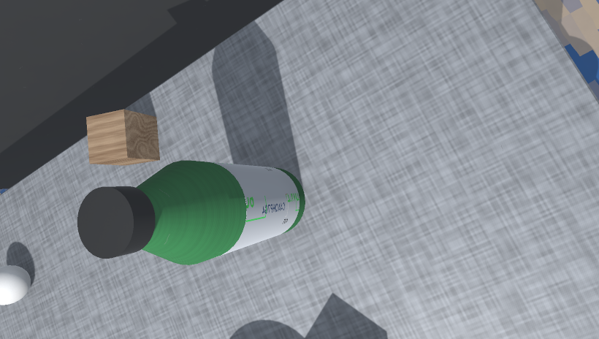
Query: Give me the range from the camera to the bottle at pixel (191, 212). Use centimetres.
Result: I'd say 18.8 cm.
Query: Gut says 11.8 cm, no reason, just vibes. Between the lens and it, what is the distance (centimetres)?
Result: It's roughly 18.8 cm from the lens.
